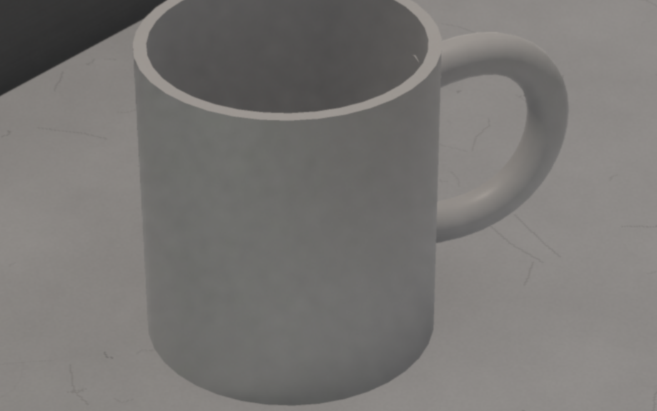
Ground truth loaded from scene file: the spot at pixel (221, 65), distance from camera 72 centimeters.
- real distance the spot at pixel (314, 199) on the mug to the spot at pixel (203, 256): 4.2 centimeters
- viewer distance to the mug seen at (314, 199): 65.1 centimeters
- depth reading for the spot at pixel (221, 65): 72 centimeters
